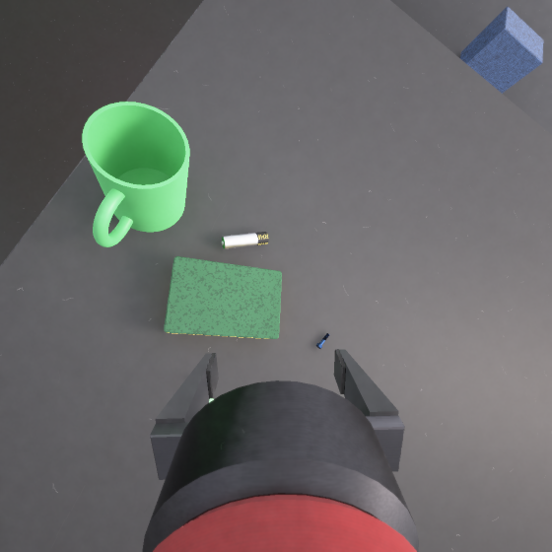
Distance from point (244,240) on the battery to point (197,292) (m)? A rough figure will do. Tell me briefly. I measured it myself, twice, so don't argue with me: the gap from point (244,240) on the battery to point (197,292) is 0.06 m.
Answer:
0.06 m
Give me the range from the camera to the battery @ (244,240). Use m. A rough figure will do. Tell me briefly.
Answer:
The depth is 0.23 m.
